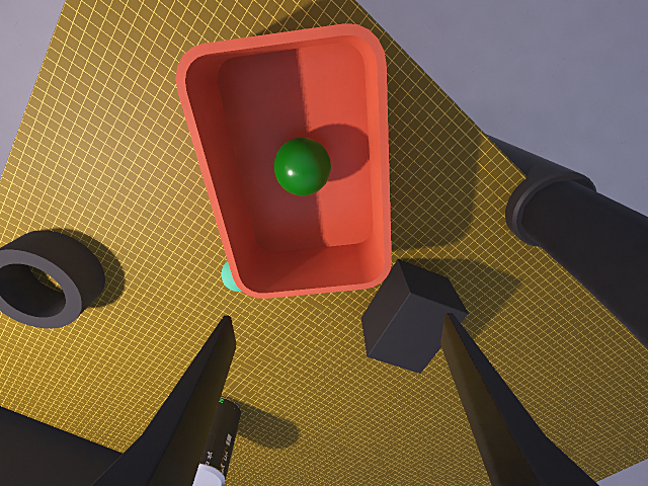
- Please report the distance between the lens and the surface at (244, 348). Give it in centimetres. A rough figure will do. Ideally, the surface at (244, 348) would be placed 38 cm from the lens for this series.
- Approx. 49 cm.
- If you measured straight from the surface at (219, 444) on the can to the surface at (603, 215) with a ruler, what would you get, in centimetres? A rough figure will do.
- Approx. 53 cm.
